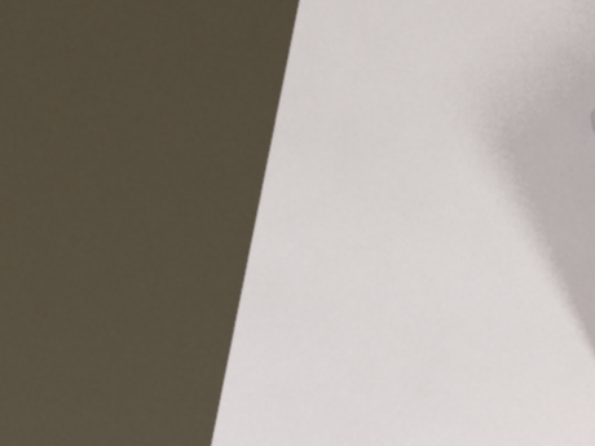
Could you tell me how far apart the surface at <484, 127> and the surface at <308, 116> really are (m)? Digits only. 0.043
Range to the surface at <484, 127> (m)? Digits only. 0.844
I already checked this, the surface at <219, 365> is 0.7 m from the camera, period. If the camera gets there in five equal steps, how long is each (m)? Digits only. 0.14
